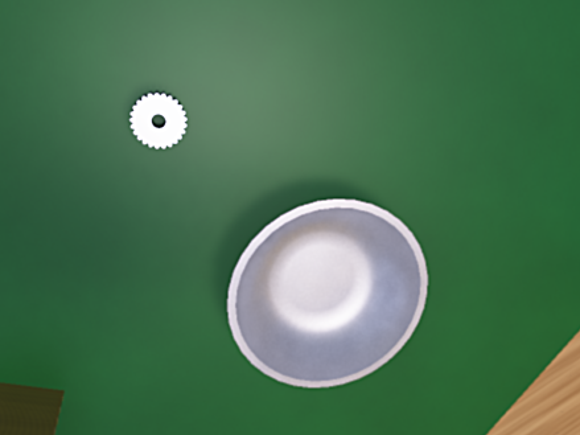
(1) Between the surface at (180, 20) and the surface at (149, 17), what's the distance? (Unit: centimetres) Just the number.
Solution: 1.1
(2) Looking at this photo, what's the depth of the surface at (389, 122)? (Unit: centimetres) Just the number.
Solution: 24.4
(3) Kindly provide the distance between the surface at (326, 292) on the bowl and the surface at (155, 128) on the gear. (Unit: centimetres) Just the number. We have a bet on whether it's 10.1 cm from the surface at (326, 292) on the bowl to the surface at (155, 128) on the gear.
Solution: 10.3
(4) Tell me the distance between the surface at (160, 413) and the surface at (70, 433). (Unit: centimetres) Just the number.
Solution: 3.9
